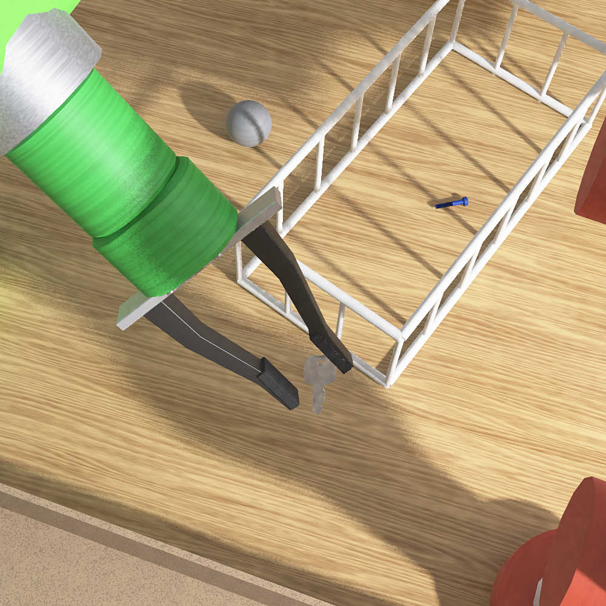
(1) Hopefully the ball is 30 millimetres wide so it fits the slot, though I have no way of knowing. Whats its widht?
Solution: Looks like 39 millimetres.
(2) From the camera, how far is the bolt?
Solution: Depth: 815 millimetres.
